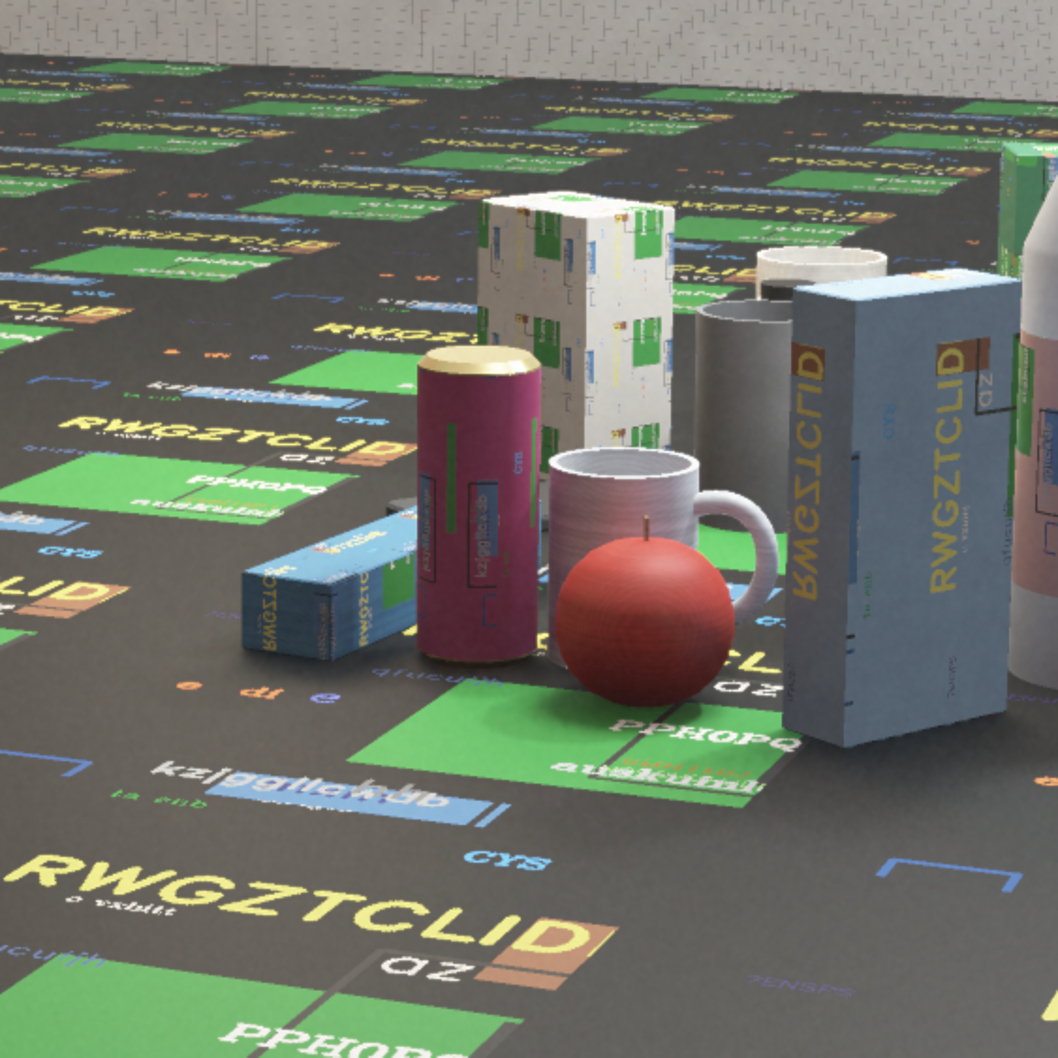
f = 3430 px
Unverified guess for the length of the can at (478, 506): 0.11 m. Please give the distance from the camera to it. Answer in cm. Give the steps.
True span ≈ 13.8 cm
Opposite edges: (477, 668), (479, 346)
Span in the image = √((479 − 477)² + (668 − 346)²) = 322 px
Distance from the camera = focal length × true span ÷ span in the image = 3430 × 13.8 ÷ 322 = 147.0 cm
